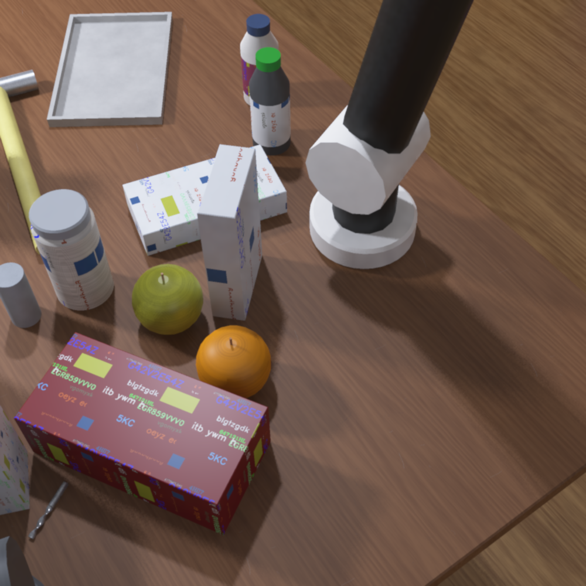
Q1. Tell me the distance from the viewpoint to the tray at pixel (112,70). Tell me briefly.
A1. 119.4 cm from the camera.

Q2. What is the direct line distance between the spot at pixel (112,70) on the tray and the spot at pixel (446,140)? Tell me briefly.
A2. Roughly 126.2 cm.

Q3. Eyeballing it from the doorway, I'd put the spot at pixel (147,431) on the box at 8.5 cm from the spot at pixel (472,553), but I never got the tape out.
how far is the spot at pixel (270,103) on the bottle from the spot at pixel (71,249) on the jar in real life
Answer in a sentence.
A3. My estimate is 31.7 cm.

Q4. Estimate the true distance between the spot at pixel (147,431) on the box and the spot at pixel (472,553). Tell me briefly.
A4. 32.3 cm or so.

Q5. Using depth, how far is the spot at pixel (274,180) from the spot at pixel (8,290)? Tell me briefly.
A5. Roughly 33.4 cm.

